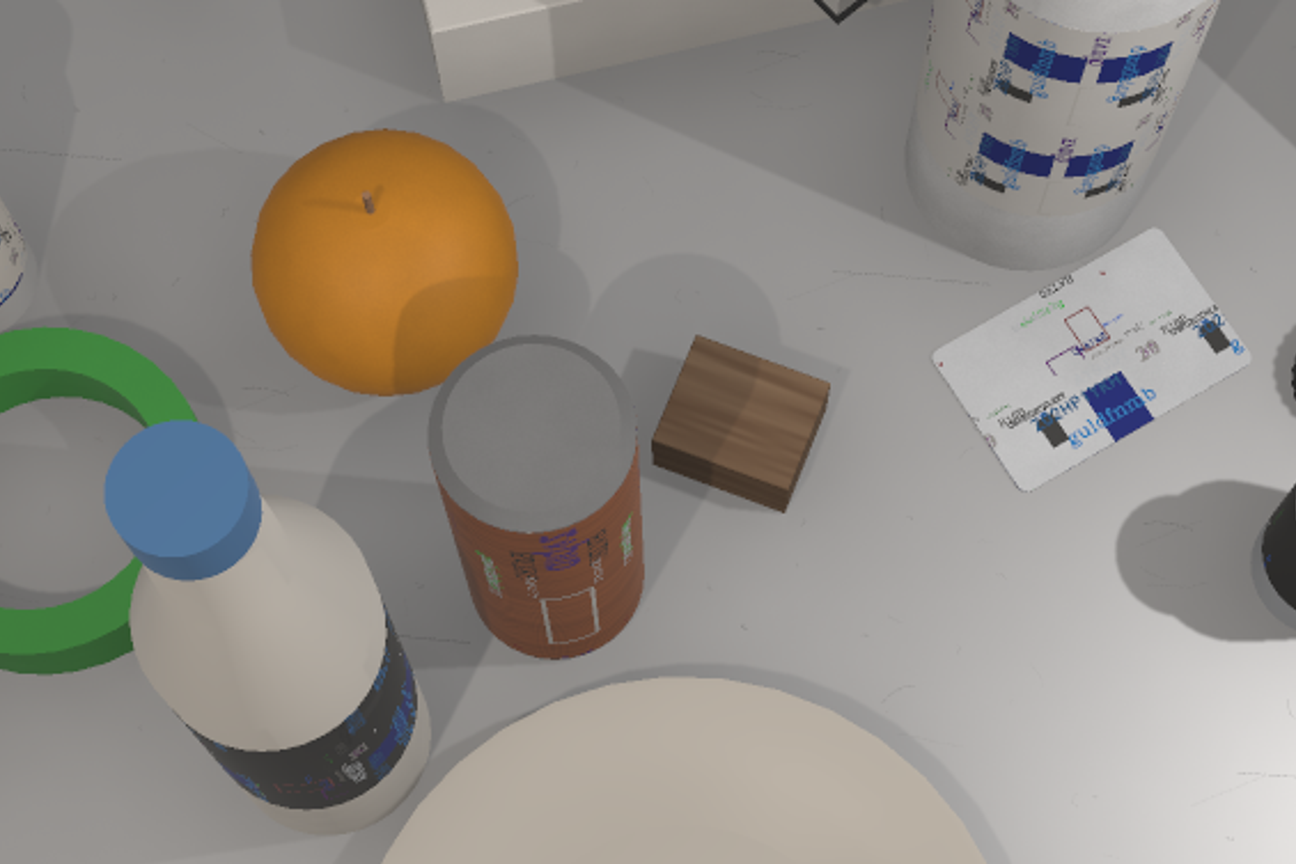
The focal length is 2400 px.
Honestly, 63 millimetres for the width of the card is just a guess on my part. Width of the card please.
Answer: 53 millimetres
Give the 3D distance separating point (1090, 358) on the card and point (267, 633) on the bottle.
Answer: 311 millimetres
